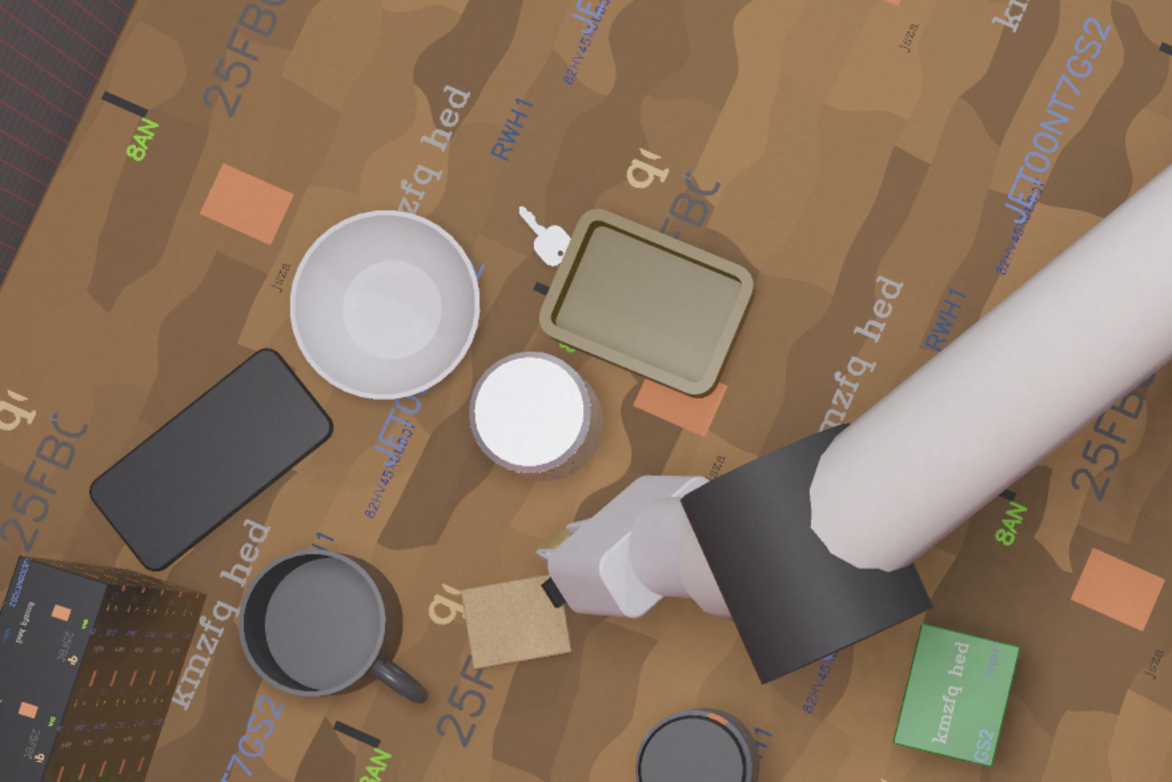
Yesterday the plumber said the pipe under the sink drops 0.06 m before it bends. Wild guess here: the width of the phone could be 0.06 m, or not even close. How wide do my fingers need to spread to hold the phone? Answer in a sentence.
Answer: It measures about 0.07 m.
